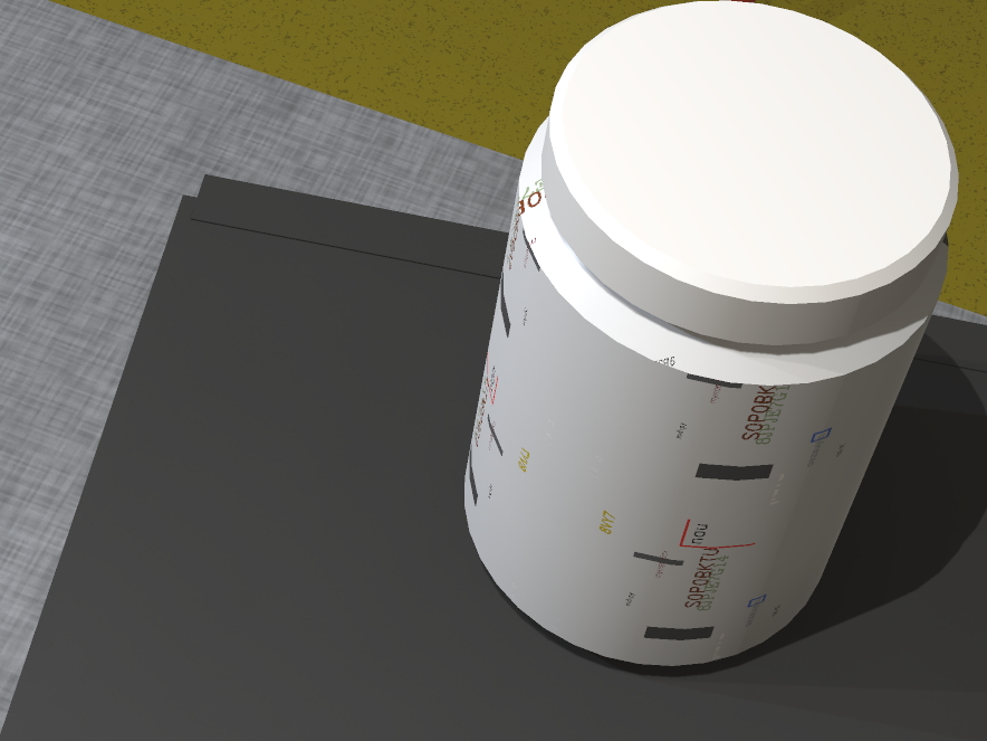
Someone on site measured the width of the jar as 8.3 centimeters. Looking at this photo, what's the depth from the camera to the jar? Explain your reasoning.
Physical size ≈ 8.3 cm (your figure)
Edge pixels: (498, 296), (907, 371)
Size in pixels = √((907 - 498)² + (371 - 296)²) = 416 px
Focal length ≈ 2180 px
Distance from the camera = focal length × physical size / size in pixels = 2180 × 8.3 / 416 = 43.5 cm
